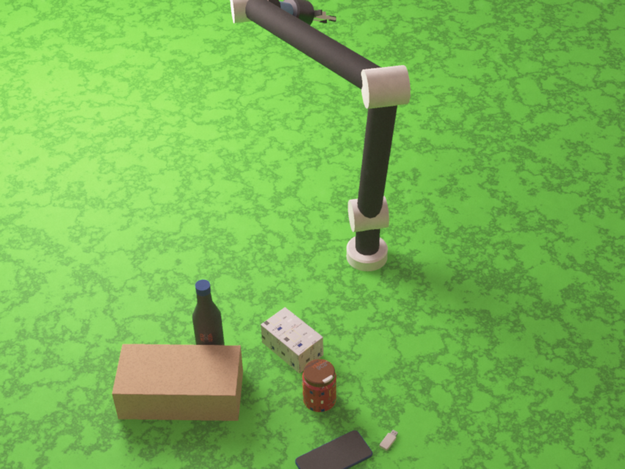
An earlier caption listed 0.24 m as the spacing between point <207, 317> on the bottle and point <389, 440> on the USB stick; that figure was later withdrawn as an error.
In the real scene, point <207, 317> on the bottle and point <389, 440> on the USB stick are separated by 0.44 m, point to point.
